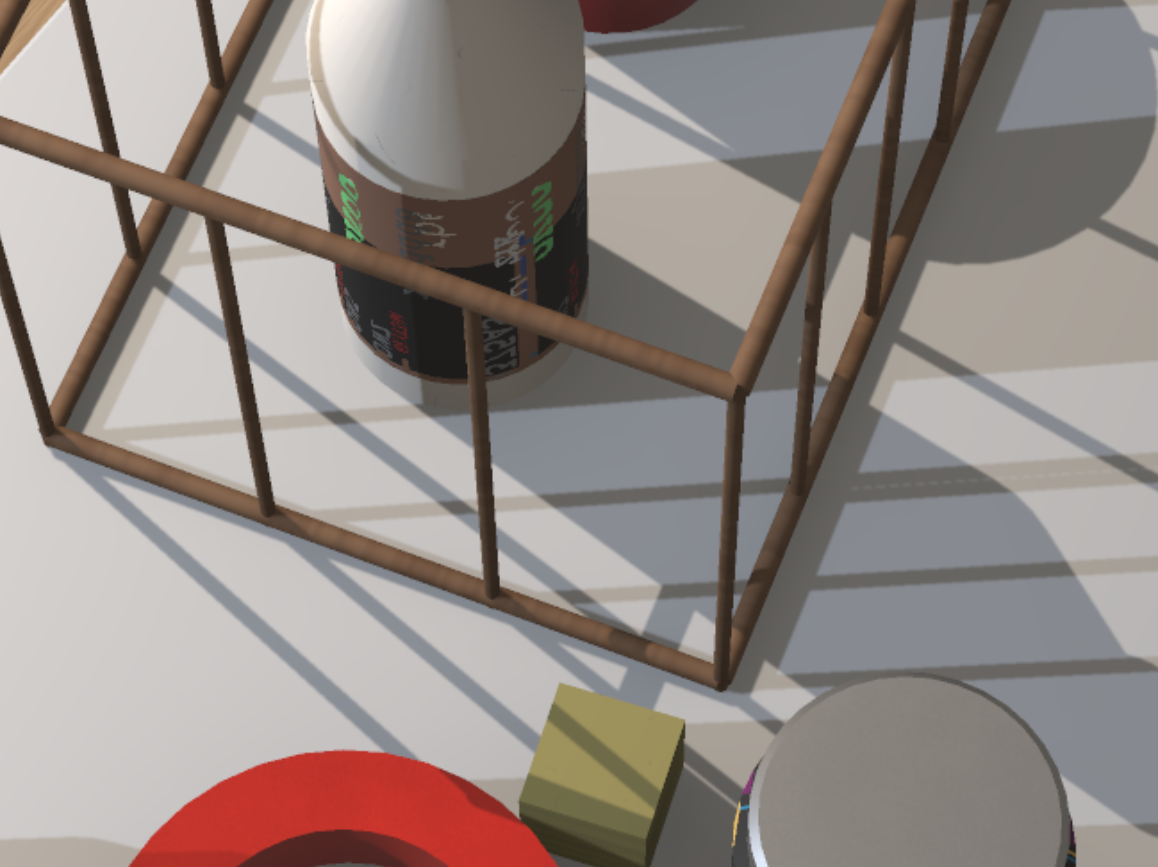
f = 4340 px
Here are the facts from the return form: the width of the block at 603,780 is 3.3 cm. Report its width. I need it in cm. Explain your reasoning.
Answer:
Real size = 3.3 cm (given)
Answer: 3.3 cm
